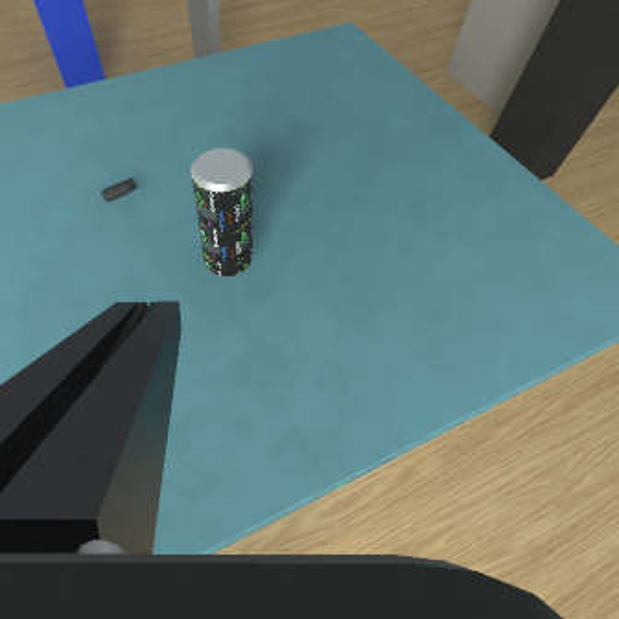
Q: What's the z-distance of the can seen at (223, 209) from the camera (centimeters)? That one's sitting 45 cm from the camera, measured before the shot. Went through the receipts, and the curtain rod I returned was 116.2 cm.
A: 45 cm
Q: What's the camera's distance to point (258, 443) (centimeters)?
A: 47.4 cm
